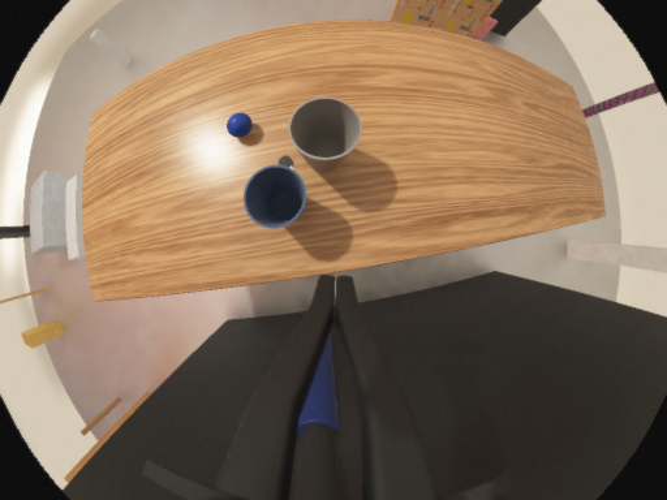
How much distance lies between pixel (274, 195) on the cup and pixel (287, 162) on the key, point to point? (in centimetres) 5.9
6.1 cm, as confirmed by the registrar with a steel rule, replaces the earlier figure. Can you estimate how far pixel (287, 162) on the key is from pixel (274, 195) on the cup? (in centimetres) 6.1
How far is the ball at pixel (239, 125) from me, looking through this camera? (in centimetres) 30.1
